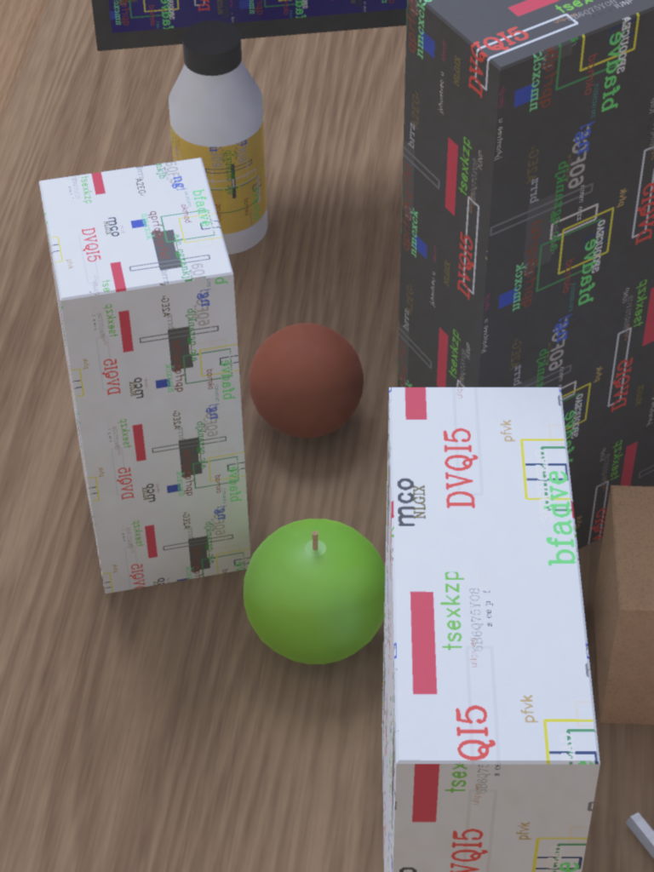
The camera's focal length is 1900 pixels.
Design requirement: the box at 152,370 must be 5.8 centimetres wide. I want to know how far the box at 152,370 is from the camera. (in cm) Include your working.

Real size ~ 7.0 cm
Edge pixels: (70, 387), (238, 362)
Size in the image = sqrt((238 - 70)**2 + (387 - 362)**2) = 170 px
Depth = focal length * real size / size in the image = 1900 * 7.0 / 170 = 78.2 cm
